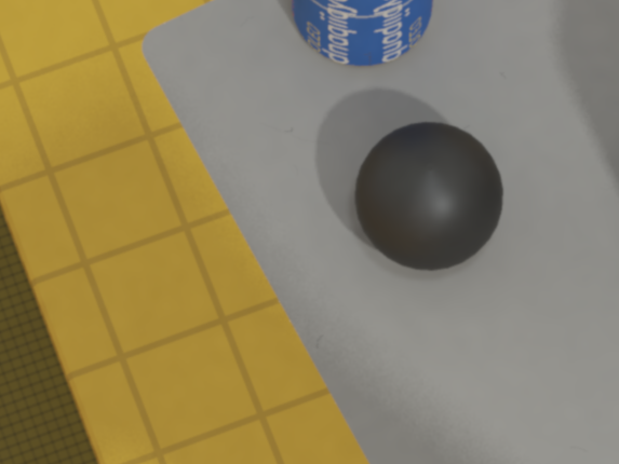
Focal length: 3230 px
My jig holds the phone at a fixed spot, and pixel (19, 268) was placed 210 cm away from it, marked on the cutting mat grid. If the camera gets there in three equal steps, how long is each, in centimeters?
70 cm
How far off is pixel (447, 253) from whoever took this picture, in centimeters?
120 cm
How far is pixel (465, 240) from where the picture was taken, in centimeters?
120 cm
